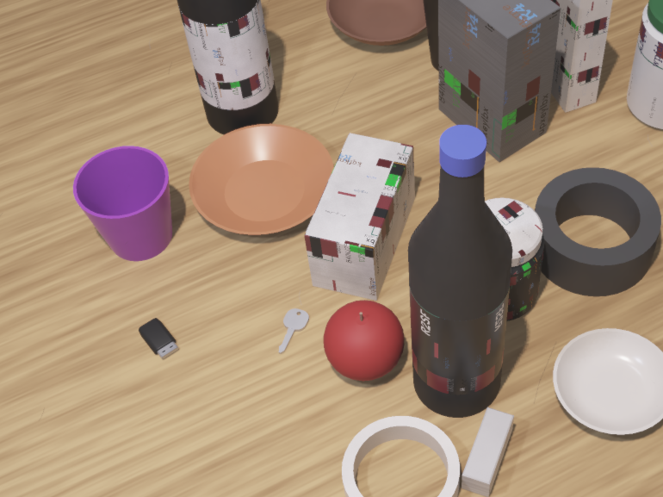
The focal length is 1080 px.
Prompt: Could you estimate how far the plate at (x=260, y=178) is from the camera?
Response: roughly 1.078 m

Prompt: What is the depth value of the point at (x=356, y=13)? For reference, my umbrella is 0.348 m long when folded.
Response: roughly 1.214 m

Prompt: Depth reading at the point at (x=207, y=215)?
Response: roughly 1.03 m

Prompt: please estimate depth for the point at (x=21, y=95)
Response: roughly 1.181 m

